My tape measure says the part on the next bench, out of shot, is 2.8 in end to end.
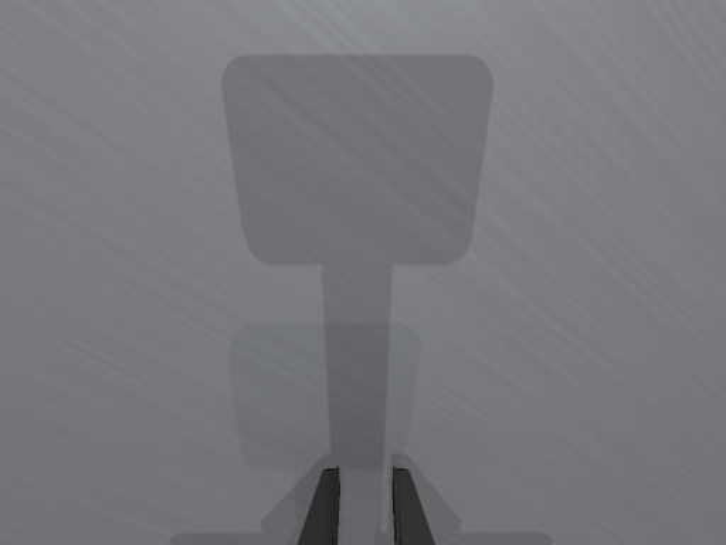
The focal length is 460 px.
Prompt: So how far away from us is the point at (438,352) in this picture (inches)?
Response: 4.4

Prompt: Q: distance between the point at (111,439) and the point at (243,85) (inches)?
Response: 4.2

